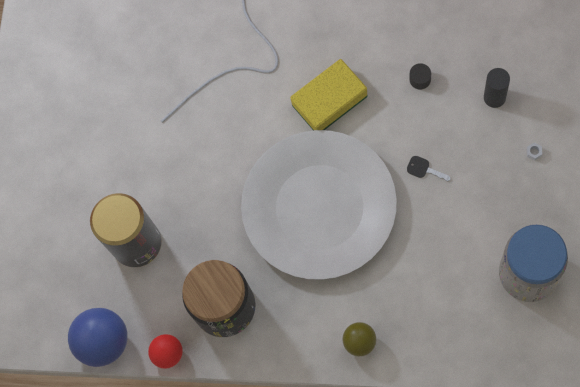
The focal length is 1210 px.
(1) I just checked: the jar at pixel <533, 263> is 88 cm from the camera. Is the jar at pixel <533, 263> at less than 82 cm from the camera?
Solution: No.
